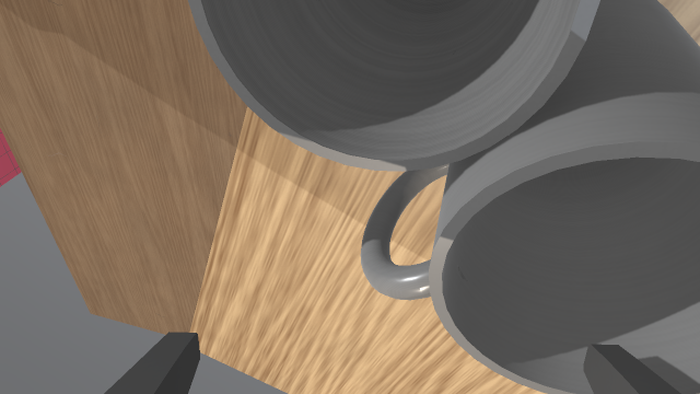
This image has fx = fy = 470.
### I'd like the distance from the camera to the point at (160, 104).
~9 inches.

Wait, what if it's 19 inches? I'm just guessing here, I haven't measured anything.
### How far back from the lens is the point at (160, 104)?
~9 inches.

